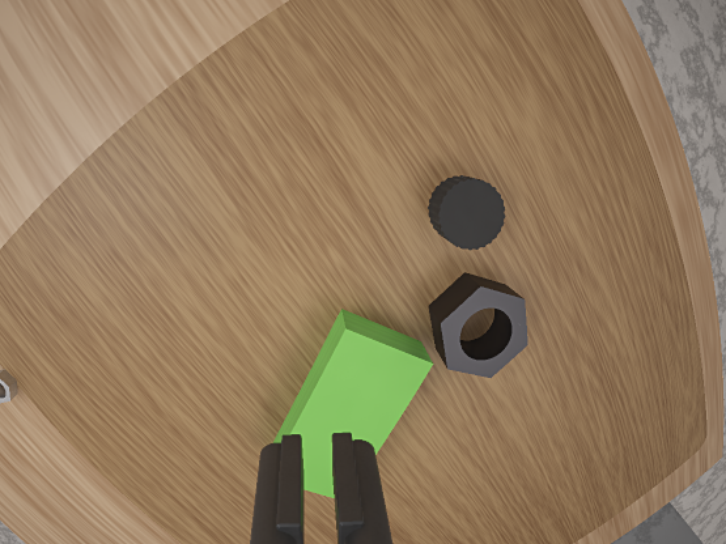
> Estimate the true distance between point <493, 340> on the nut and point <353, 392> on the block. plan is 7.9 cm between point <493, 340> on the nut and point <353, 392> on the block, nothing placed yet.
6.8 cm
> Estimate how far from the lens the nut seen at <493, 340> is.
19.9 cm
